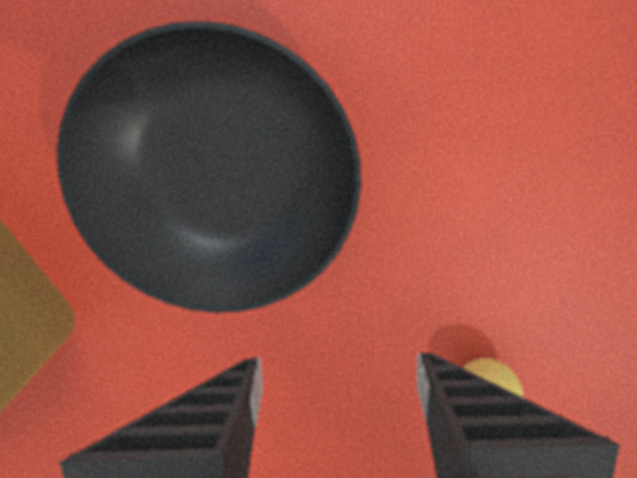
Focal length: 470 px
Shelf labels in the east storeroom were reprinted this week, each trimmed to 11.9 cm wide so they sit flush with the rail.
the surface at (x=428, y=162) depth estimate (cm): 25.9
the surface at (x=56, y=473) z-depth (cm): 36.3
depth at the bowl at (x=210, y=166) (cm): 26.1
